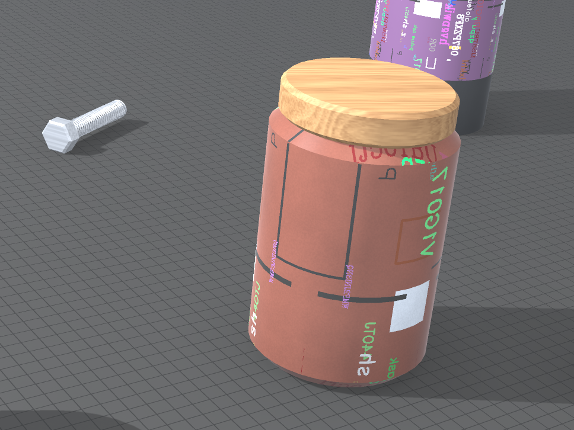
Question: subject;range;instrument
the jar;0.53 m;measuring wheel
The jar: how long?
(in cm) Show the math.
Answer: Distance = 53.0 cm (as stated)
Edges: (322, 383), (376, 60)
Size in pixels = √((376 - 322)² + (383 - 60)²) = 327 px
Focal length ≈ 1230 px
Real size = distance · size in pixels / focal length = 53.0 · 327 / 1230 = 14.1 cm
